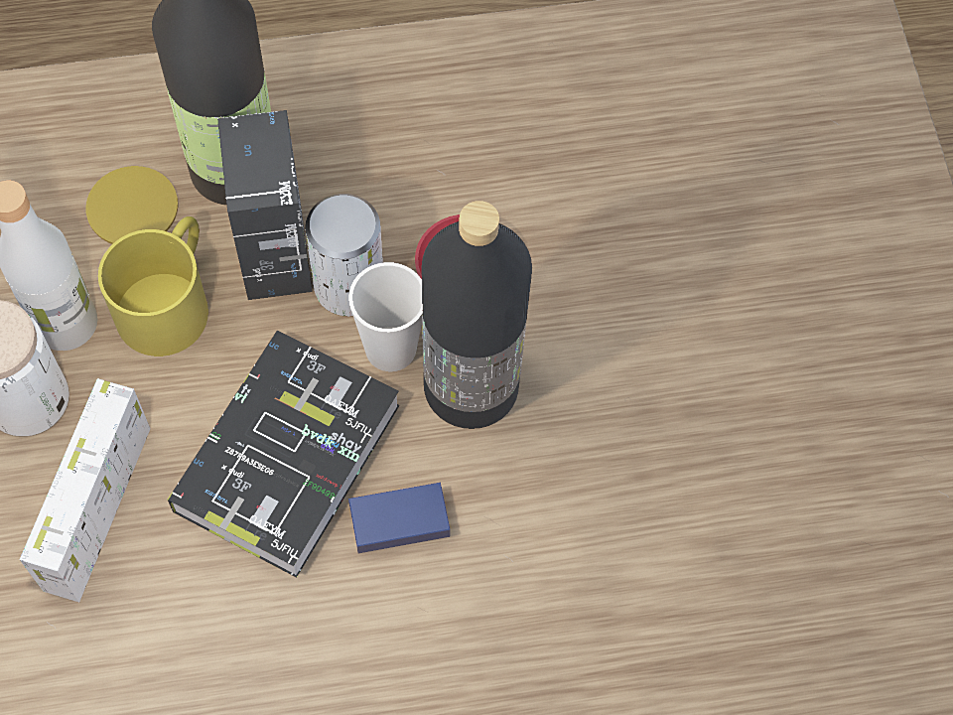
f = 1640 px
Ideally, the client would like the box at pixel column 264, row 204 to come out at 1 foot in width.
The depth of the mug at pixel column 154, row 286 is 5.1 feet.
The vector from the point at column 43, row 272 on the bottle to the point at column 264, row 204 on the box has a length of 0.6 feet.
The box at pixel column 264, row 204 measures 0.2 feet across.
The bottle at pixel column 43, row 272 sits 4.6 feet from the camera.
